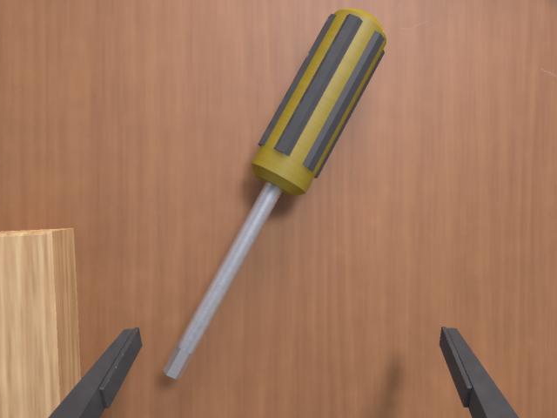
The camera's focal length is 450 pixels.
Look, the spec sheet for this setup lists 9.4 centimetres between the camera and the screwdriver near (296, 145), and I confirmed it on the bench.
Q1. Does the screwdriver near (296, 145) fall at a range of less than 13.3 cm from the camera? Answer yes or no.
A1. yes

